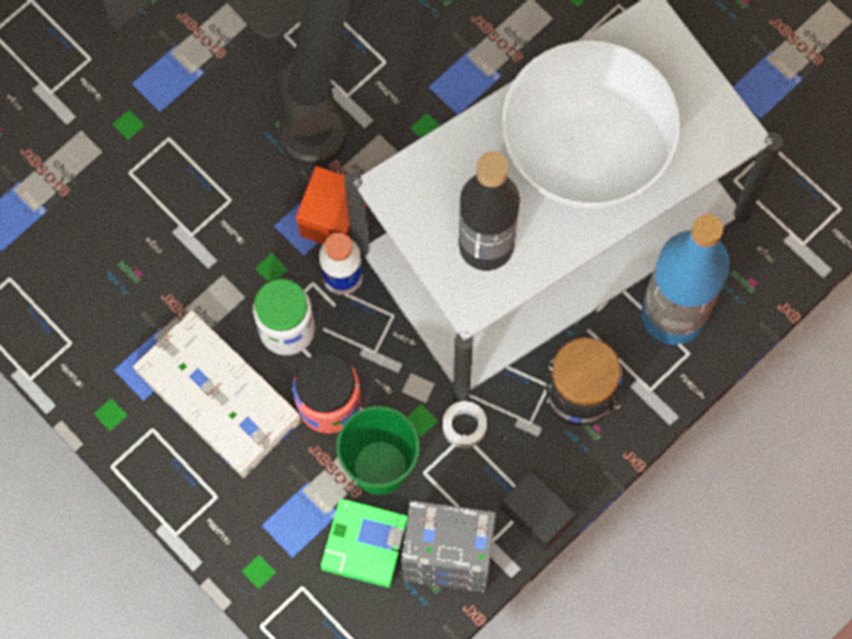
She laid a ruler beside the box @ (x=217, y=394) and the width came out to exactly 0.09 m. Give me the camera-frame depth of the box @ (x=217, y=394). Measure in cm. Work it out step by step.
Real size ≈ 9.0 cm (given)
Edge pixels: (187, 423), (246, 363)
Size in pixels = √((246 − 187)² + (423 − 363)²) = 84 px
Focal length ≈ 2010 px
Depth = focal length × real size ÷ size in pixels = 2010 × 9.0 ÷ 84 = 215.4 cm
